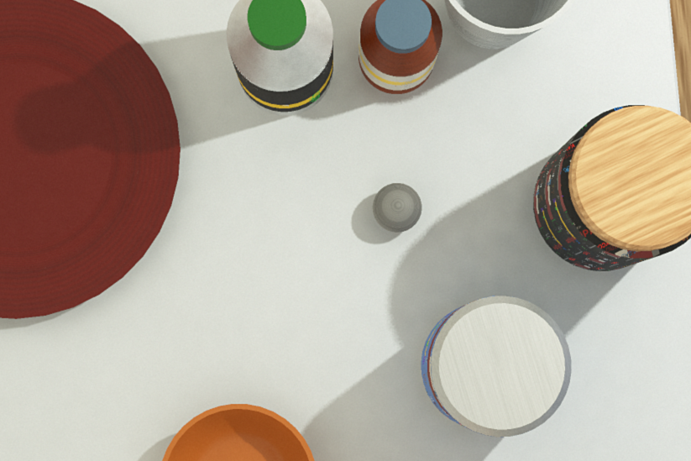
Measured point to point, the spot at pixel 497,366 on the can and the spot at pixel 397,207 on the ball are 13.1 cm apart.
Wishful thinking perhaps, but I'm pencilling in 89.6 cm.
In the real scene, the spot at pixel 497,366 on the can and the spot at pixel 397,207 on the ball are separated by 13.1 cm, point to point.
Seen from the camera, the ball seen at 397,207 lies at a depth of 95.8 cm.
